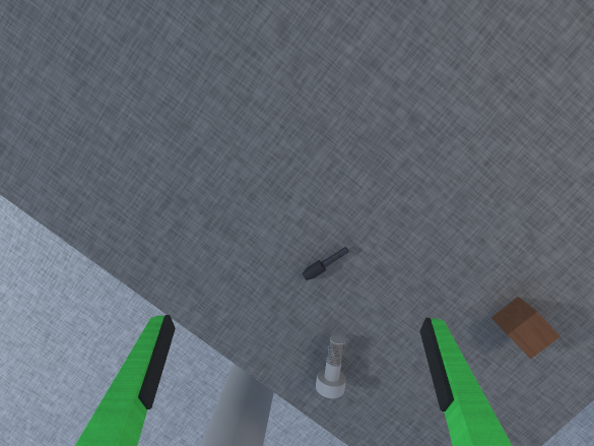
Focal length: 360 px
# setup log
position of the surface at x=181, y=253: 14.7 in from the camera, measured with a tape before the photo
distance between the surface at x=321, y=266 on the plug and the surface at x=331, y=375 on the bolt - 4.4 in.
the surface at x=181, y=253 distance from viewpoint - 14.7 in.
